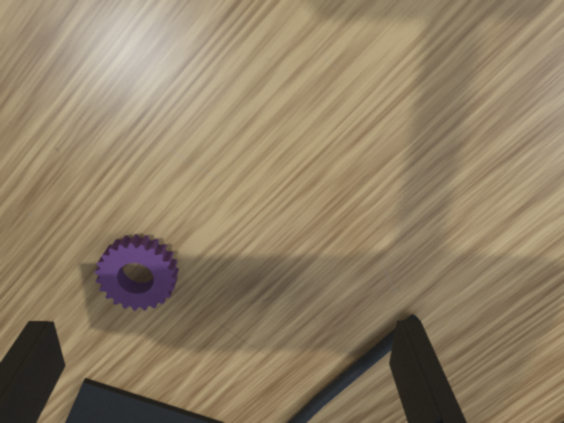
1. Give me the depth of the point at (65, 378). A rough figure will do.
18 centimetres
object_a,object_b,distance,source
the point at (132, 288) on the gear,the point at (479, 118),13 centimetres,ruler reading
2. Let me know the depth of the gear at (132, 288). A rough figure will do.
16 centimetres
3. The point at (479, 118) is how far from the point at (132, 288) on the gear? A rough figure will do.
13 centimetres
